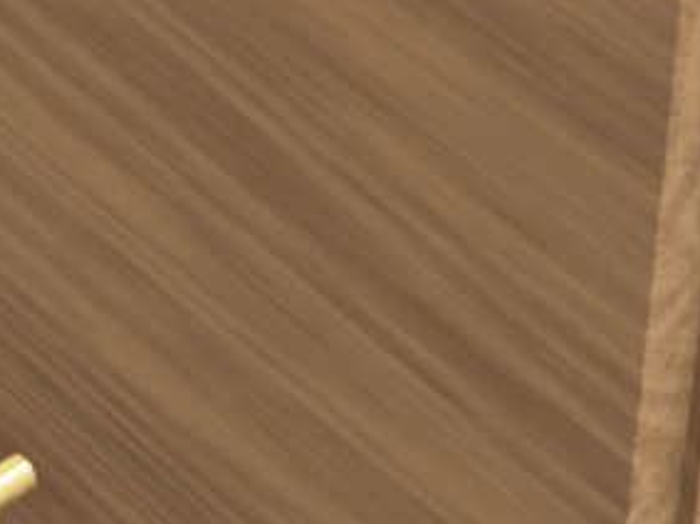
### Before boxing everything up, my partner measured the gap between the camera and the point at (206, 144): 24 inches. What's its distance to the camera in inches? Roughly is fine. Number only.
24

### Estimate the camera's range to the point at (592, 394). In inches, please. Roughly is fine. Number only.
21

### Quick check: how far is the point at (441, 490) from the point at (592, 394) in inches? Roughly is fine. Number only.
3

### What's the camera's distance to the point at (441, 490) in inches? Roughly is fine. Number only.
24

